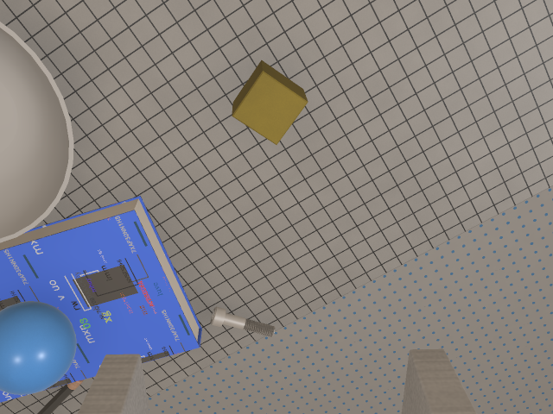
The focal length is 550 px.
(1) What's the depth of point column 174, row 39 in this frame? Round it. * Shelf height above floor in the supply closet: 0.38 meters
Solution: 0.37 meters.
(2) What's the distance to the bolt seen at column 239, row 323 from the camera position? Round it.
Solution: 0.46 meters.
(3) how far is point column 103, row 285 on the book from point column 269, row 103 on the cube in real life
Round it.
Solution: 0.19 meters.
